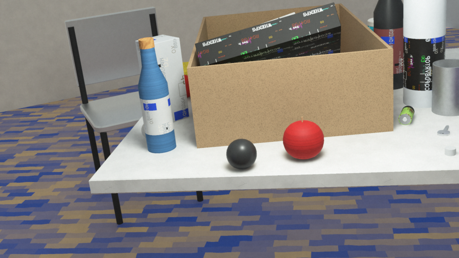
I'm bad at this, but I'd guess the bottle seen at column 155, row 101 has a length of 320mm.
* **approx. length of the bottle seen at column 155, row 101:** 236mm
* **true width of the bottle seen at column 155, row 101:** 58mm
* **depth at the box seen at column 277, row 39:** 1226mm
